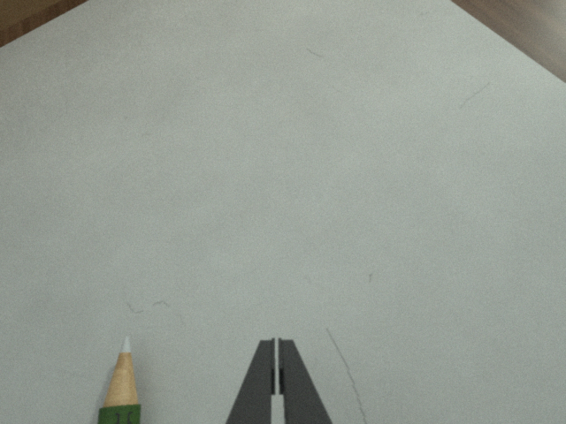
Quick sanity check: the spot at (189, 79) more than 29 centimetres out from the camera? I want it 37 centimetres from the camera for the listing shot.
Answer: No
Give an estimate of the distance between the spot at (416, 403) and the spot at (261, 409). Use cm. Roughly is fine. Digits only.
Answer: 7
